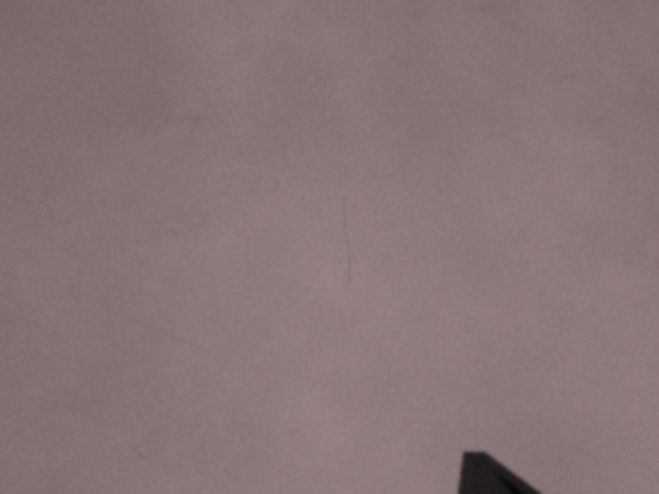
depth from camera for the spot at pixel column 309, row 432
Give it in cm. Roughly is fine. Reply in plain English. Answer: Close to 19 cm.
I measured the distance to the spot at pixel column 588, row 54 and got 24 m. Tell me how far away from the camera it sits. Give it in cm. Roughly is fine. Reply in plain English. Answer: About 24 cm, going by the photo. Is 24 m a typo?
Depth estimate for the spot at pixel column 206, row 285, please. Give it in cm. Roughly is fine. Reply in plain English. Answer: That's 19 cm.
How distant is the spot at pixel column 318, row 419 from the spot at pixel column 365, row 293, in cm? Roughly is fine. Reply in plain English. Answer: Roughly 3 cm in a straight line.
